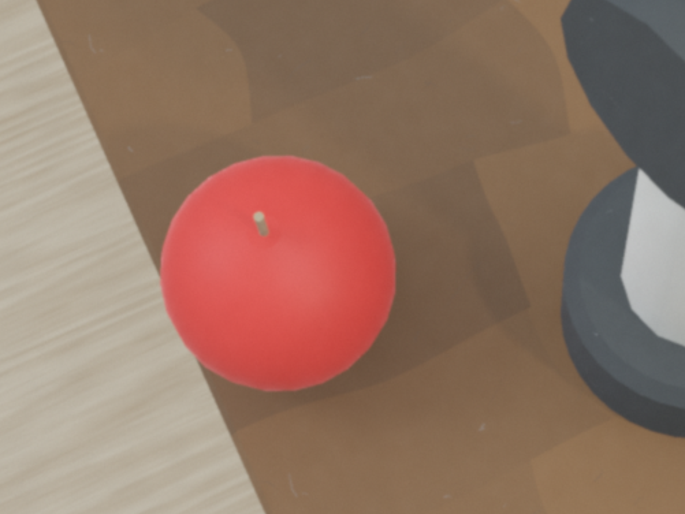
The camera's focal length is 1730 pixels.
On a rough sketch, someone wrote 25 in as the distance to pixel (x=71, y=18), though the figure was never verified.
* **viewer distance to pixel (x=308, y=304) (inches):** 17.3
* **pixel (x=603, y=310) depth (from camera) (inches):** 17.7
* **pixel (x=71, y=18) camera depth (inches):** 21.2
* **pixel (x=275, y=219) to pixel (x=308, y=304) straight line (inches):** 0.9
